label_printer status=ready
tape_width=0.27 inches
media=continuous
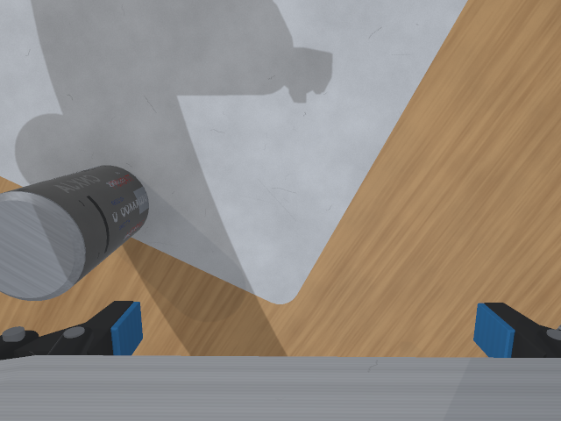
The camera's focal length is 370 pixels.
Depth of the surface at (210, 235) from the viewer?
roughly 13.3 inches
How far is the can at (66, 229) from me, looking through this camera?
roughly 8.1 inches
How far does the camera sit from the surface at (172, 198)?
roughly 12.9 inches
